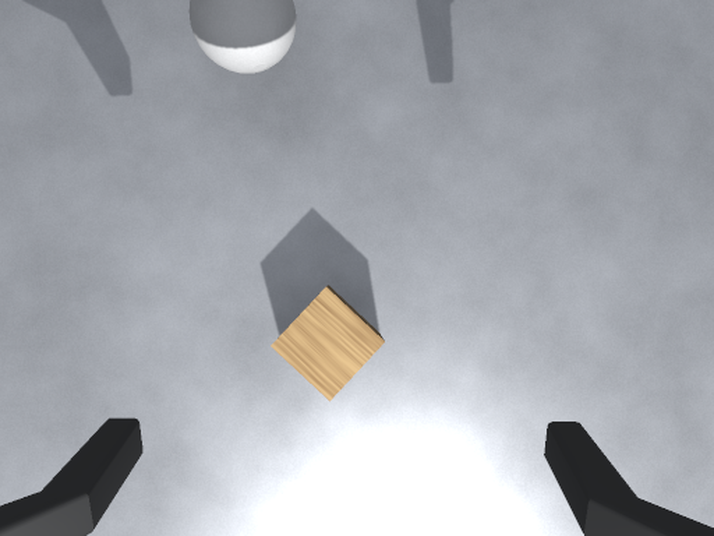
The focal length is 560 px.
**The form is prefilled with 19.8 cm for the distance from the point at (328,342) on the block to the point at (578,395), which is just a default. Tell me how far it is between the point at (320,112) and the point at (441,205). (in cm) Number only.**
6.7

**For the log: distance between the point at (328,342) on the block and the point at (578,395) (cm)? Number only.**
11.8

